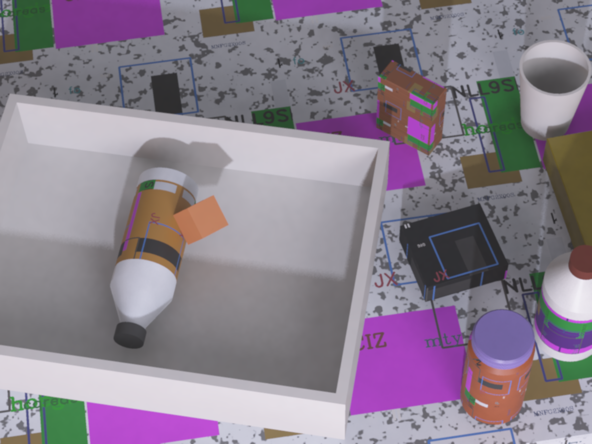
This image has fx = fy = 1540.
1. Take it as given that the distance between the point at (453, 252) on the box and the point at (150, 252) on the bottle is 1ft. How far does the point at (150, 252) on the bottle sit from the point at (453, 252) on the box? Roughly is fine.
1ft
